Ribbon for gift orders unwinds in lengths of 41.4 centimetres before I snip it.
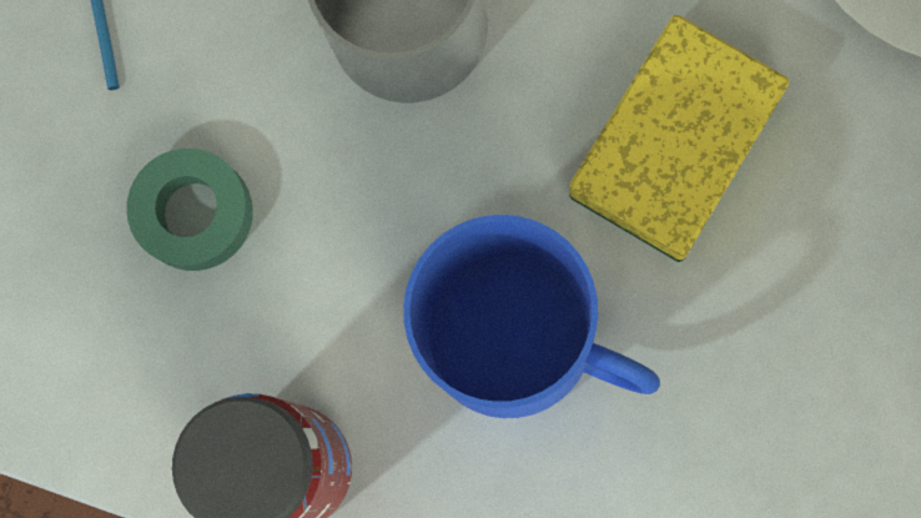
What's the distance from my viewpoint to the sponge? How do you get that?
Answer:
True span: about 6.9 cm
Edges: (619, 102), (736, 172)
Span in the image = sqrt((736 - 619)^2 + (172 - 102)^2) = 136 px
Focal length: about 1450 px
Distance from the camera = focal length * true span / span in the image = 1450 * 6.9 / 136 = 73.6 cm
